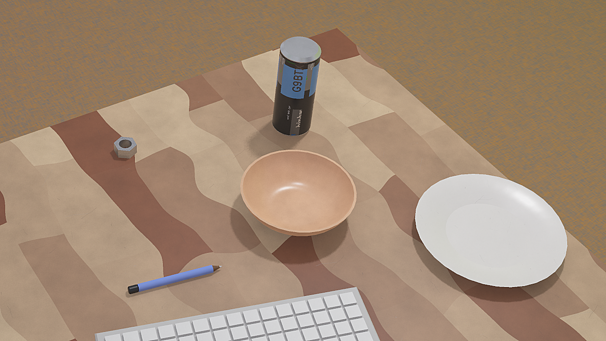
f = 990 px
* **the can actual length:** 0.139m
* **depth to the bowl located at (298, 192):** 1.255m
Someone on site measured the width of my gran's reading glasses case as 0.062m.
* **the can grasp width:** 0.052m
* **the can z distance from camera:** 1.272m
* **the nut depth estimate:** 1.284m
